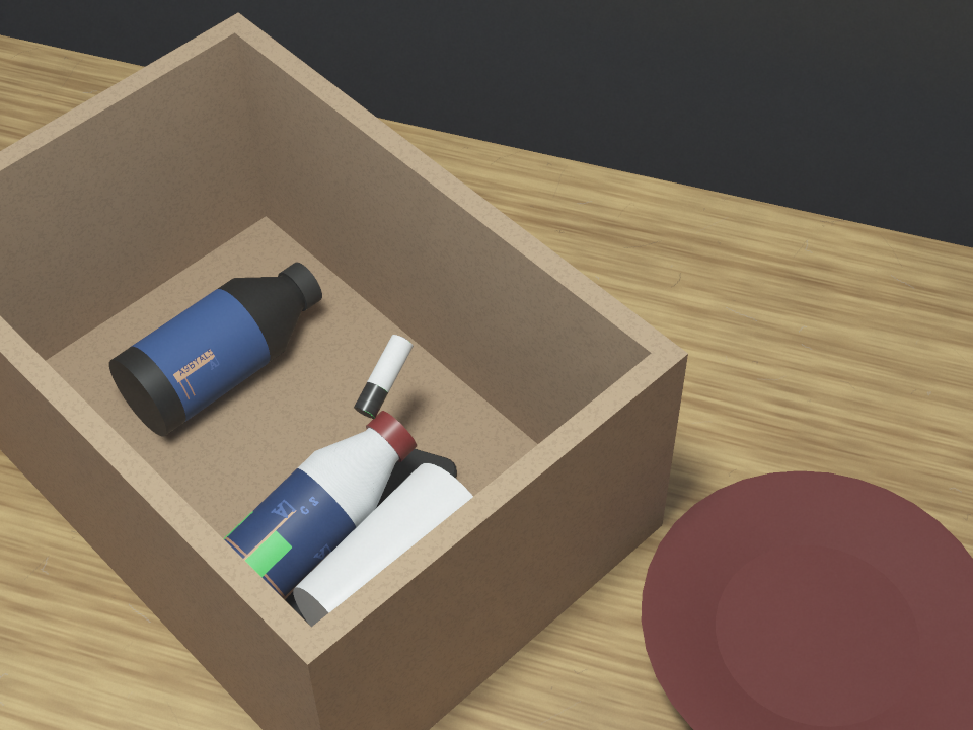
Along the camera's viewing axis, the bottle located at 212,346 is 991 mm out.
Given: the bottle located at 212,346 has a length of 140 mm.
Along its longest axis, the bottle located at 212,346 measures 140 mm.
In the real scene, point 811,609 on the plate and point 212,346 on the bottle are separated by 386 mm, point to point.
